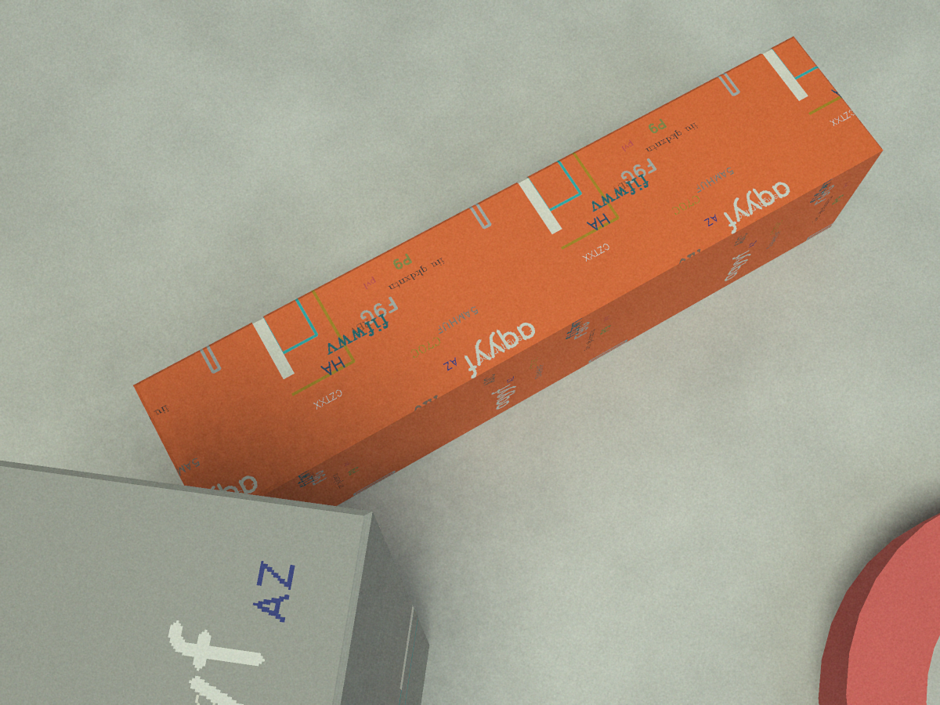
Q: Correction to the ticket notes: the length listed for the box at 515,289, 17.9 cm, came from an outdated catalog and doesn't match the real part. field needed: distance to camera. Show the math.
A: Actual span ≈ 19.6 cm
Endpoints: (178, 475), (856, 116)
Apparent span = √((856 - 178)² + (475 - 116)²) = 767 px
Focal length ≈ 1150 px
Distance from the camera = focal length × actual span / apparent span = 1150 × 19.6 / 767 = 29.4 cm
